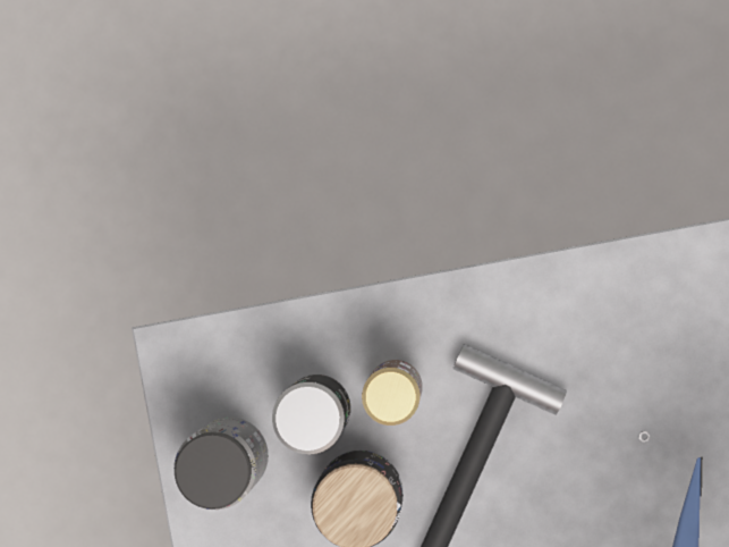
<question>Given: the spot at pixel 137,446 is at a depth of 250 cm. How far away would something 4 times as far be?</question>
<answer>1000 cm</answer>
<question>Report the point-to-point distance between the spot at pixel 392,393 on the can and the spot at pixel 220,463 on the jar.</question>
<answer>15 cm</answer>
